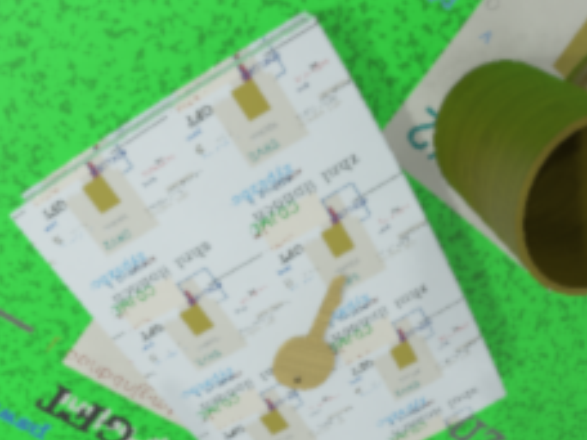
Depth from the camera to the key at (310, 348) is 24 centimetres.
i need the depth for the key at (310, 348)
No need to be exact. Using the given value, 24 centimetres.
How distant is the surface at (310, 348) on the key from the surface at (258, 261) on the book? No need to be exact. I get 4 centimetres.
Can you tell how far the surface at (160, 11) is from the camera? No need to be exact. 21 centimetres from the camera.
